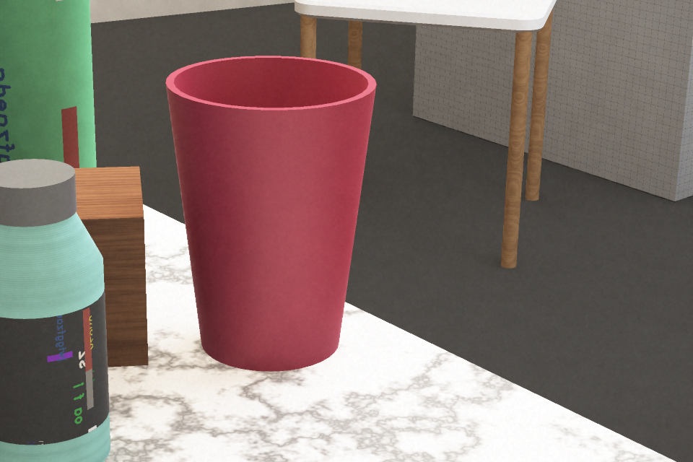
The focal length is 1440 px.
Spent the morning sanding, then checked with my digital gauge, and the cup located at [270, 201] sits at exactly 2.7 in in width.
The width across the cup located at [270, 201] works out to 2.7 in.
